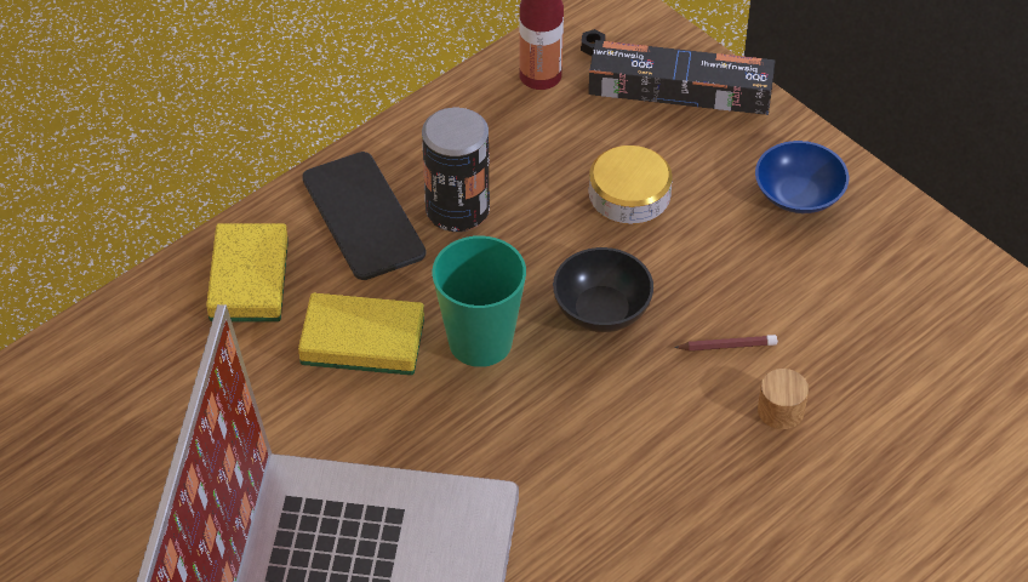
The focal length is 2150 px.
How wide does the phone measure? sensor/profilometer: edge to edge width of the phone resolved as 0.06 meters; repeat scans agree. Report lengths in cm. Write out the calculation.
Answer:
Real size = 6.0 cm (your figure)
So the width is 6.0 cm.
